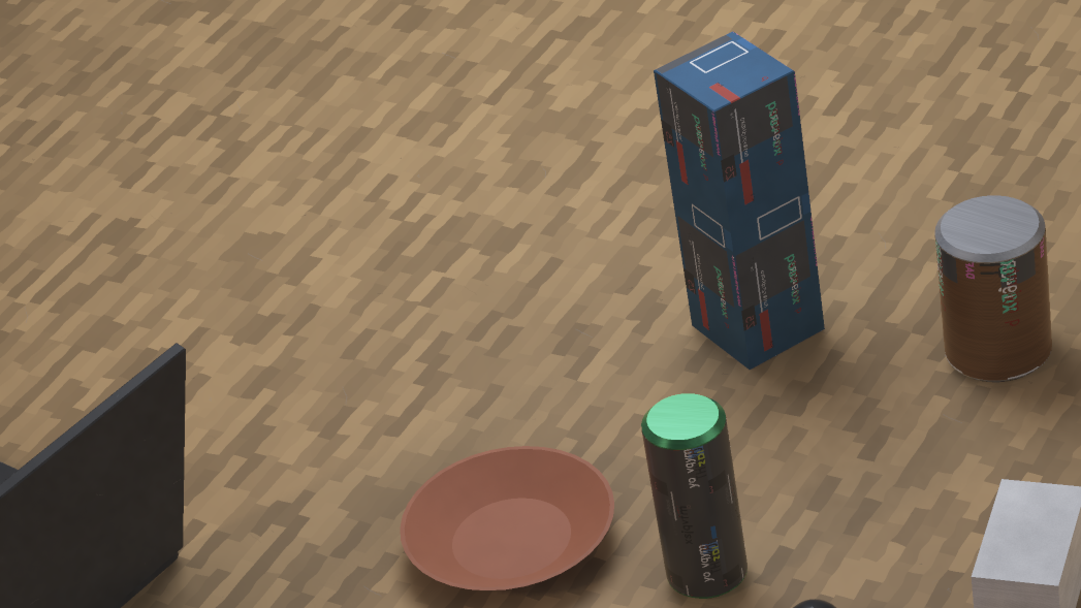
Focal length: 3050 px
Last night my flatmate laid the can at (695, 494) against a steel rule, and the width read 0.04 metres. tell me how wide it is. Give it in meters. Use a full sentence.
The can at (695, 494) has a width of 0.04 metres.
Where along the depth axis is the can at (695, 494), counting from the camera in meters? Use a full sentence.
Relative to the camera, the can at (695, 494) sits at a depth of 1.45 metres.
